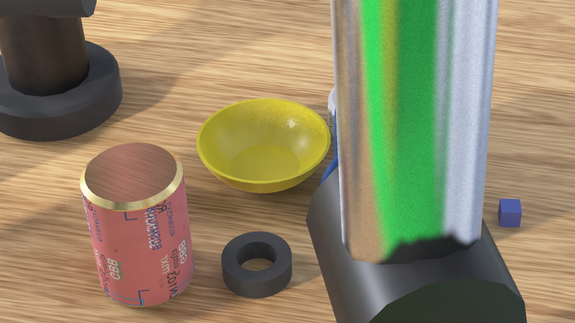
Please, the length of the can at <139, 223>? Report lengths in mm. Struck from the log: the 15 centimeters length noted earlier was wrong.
About 125 millimeters.
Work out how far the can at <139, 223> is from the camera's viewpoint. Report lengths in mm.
About 714 millimeters.
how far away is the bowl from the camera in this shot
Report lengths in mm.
About 923 millimeters.
